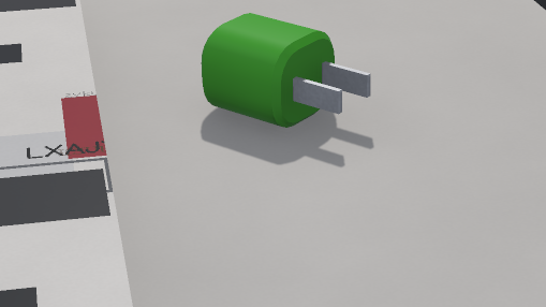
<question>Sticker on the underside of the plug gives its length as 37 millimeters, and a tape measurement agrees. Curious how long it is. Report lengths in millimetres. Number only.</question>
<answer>37</answer>
